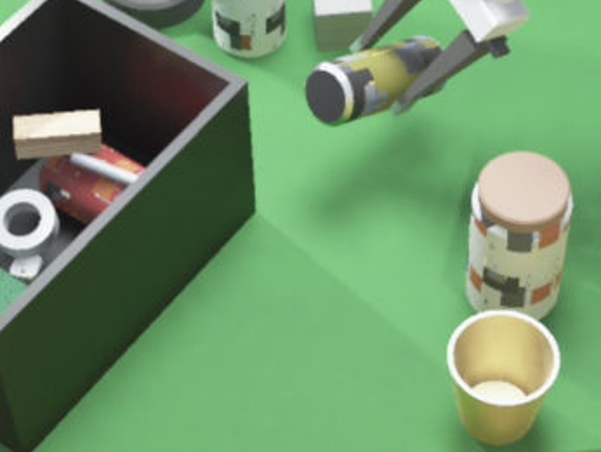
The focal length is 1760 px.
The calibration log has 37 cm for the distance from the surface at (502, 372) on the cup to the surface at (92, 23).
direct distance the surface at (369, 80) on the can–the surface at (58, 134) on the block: 22 cm
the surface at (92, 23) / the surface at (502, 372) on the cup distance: 37 cm
